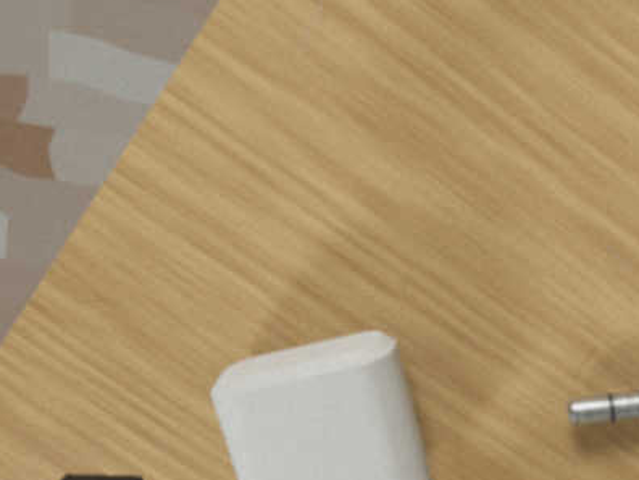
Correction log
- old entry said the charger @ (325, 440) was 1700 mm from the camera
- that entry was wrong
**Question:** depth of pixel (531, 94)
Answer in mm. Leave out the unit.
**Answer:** 172

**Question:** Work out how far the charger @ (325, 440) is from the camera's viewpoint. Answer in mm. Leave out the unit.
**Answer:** 171

